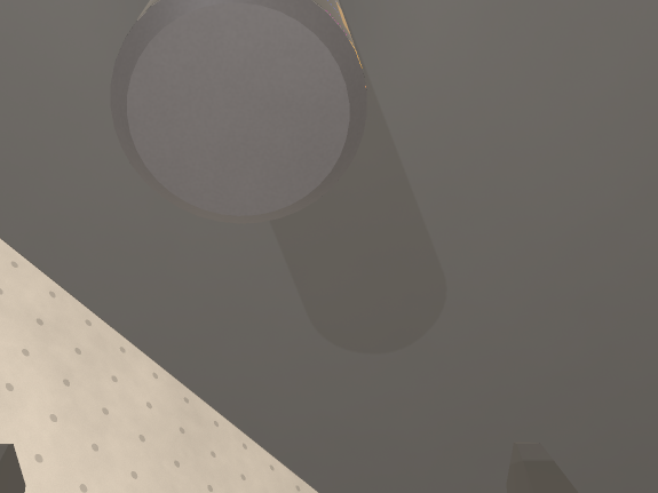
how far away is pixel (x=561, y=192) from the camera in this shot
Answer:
around 316 millimetres
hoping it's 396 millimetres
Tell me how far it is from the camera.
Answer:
around 316 millimetres
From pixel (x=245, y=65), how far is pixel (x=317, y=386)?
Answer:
around 238 millimetres
